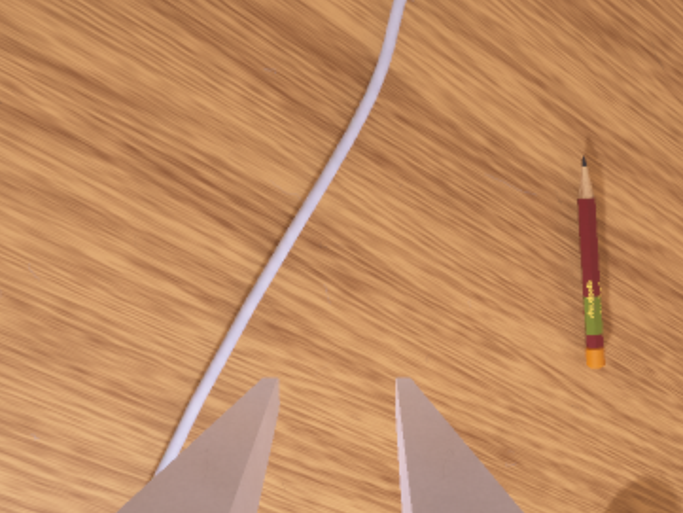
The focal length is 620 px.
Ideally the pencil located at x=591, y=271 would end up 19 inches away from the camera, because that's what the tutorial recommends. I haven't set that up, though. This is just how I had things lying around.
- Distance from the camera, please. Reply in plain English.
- The camera depth at the pencil located at x=591, y=271 is 11.8 inches.
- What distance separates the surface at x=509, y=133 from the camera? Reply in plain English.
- The surface at x=509, y=133 sits 11.5 inches from the camera.
